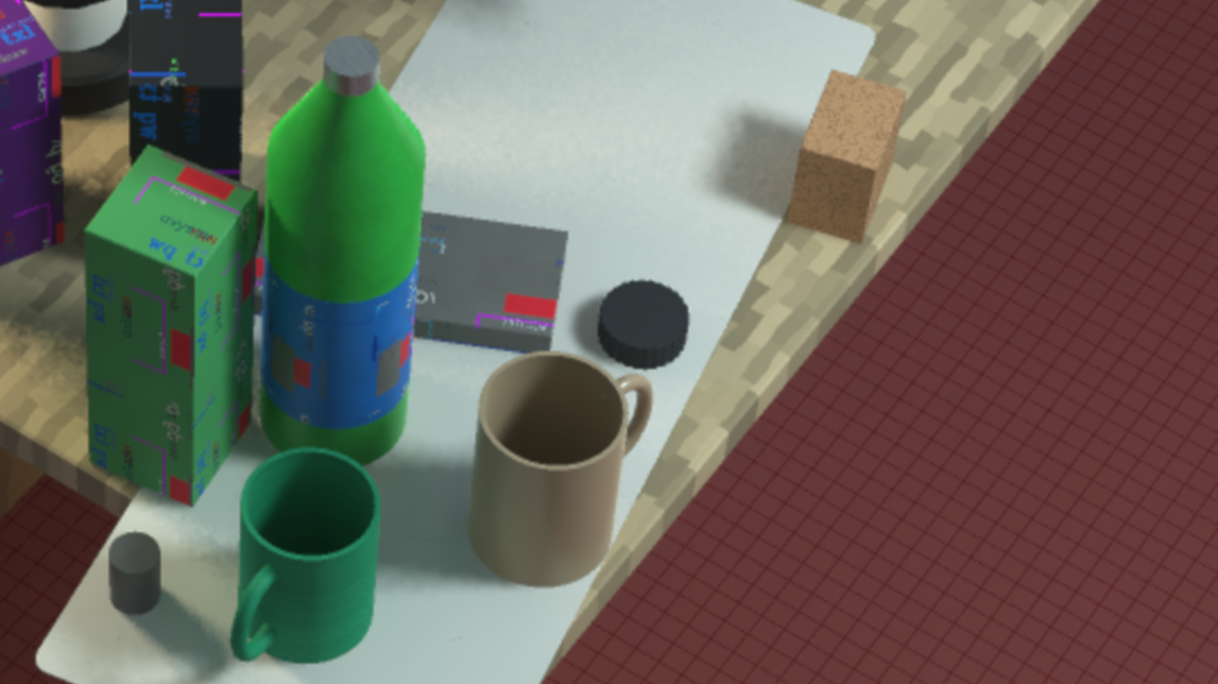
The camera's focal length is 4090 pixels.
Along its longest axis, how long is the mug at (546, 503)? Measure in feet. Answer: 0.4
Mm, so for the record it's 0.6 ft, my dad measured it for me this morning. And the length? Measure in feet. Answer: 0.6
